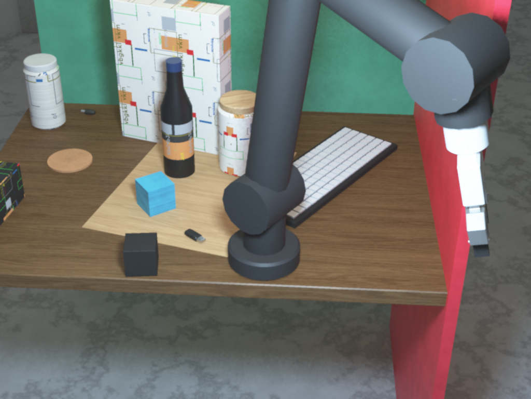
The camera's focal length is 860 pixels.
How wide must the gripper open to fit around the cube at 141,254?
About 0.06 meters.
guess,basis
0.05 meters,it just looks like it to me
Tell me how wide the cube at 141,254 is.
About 0.06 meters.
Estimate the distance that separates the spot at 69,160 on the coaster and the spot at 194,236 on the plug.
About 0.37 meters.
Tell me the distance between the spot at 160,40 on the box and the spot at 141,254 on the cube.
About 0.47 meters.
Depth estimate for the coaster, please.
About 1.69 meters.
